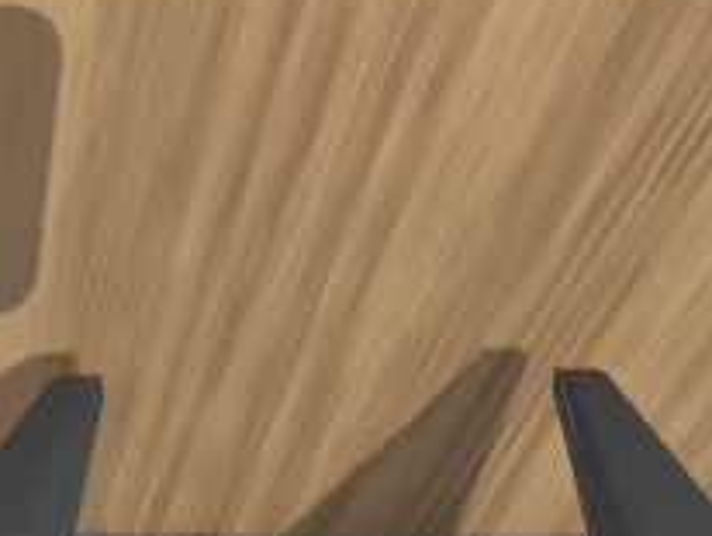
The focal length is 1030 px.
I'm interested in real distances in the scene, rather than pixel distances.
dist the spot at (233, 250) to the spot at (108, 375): 3.5 centimeters
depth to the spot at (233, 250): 15.5 centimeters
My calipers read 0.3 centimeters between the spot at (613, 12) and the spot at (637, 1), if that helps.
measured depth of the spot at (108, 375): 16.3 centimeters
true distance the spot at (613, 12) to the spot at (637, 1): 0.3 centimeters
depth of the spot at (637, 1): 12 centimeters
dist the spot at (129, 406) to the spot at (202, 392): 1.2 centimeters
